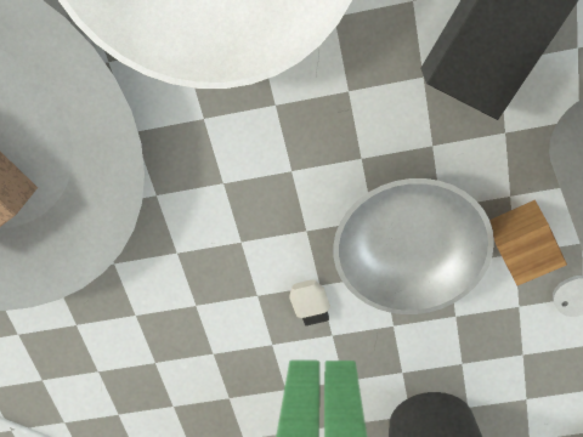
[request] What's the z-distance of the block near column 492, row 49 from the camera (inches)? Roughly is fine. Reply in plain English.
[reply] Around 12 inches.
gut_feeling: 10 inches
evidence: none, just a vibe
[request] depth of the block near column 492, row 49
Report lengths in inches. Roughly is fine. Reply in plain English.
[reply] About 12 inches.
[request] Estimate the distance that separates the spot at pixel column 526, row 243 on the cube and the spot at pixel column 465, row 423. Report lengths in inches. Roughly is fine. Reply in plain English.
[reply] 5 inches
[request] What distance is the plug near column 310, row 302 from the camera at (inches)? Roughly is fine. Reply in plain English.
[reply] That's 16 inches.
